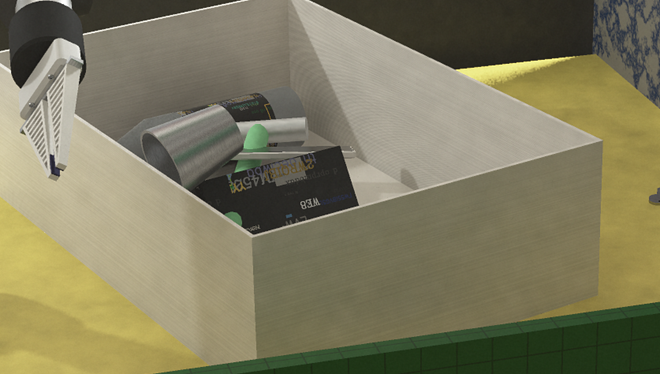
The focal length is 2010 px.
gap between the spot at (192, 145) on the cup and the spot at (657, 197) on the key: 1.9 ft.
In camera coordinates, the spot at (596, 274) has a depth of 6.8 ft.
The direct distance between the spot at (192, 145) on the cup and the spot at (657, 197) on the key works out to 1.9 ft.
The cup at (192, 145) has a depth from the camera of 6.7 ft.
